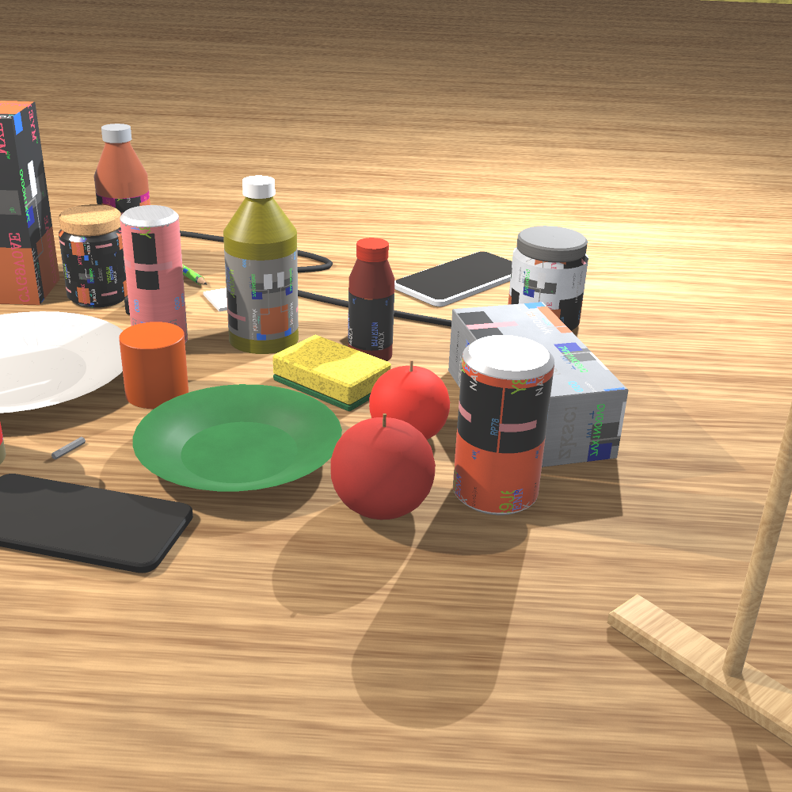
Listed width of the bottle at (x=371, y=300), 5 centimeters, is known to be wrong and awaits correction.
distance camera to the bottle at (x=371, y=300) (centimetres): 92
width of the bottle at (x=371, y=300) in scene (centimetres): 4
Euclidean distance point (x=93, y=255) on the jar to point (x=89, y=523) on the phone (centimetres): 40
